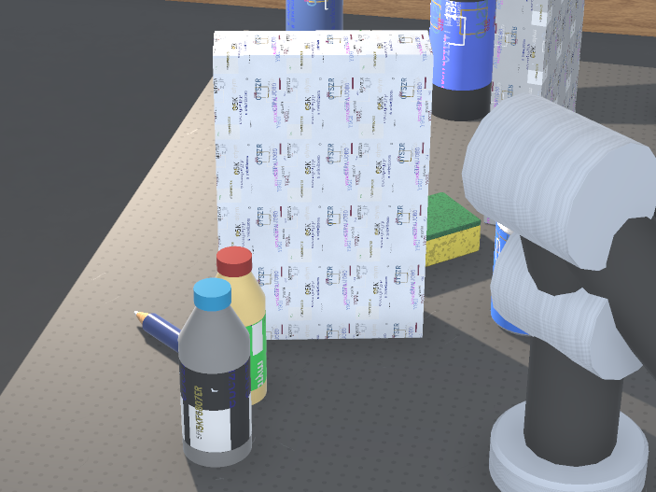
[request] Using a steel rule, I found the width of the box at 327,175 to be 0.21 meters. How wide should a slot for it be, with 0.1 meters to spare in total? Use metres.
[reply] That would be 0.31 meters.
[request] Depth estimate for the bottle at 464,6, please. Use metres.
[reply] Depth: 2.12 meters.
